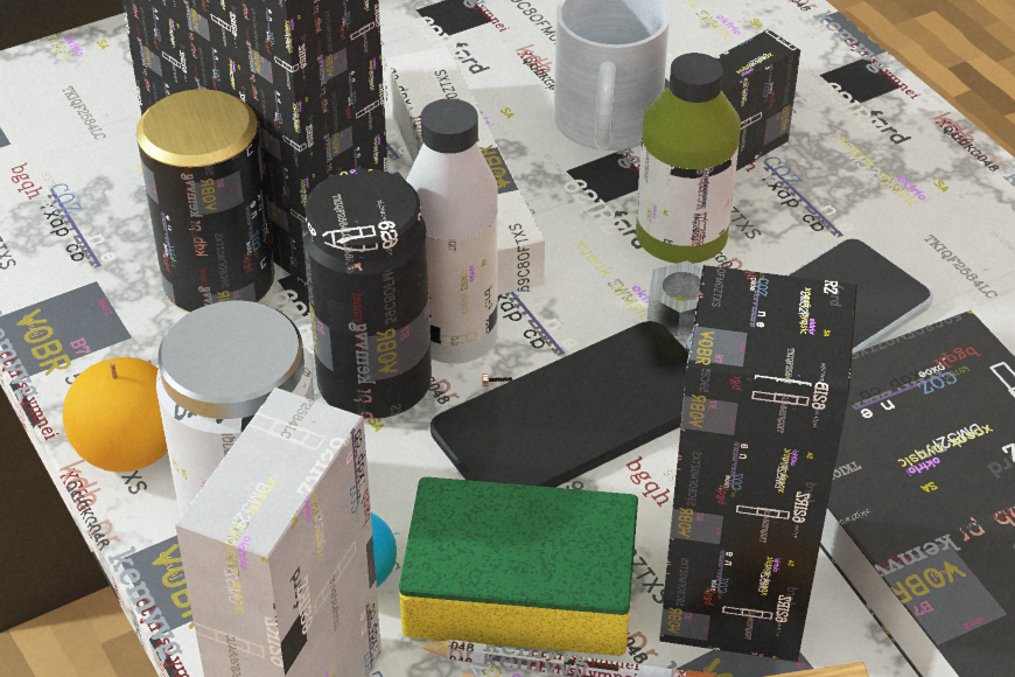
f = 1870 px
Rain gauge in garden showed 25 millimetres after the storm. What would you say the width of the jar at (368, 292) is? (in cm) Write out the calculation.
Distance ≈ 98.6 cm
Opposite edges: (308, 296), (427, 291)
Apparent span = √((427 − 308)² + (296 − 291)²) = 119 px
Physical span = distance × apparent span / focal length = 98.6 × 119 / 1870 = 6.3 cm
